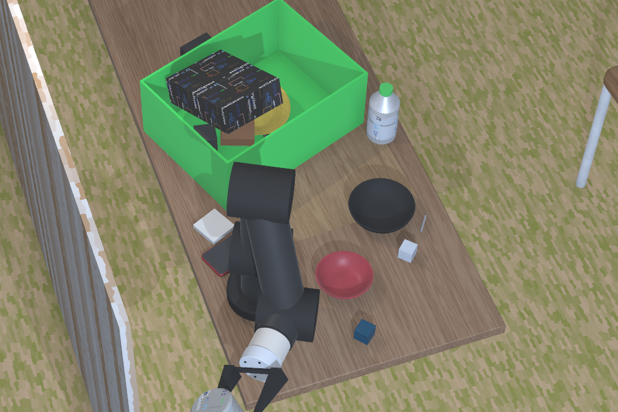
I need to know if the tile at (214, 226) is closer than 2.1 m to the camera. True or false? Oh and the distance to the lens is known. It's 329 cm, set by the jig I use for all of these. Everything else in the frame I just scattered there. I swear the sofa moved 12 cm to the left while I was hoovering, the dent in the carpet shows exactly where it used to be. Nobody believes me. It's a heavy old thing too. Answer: false
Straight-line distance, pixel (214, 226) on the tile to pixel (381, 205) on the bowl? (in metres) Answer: 0.37 m
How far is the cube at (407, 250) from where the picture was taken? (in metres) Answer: 3.24 m
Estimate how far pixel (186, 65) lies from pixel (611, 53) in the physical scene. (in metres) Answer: 1.75 m
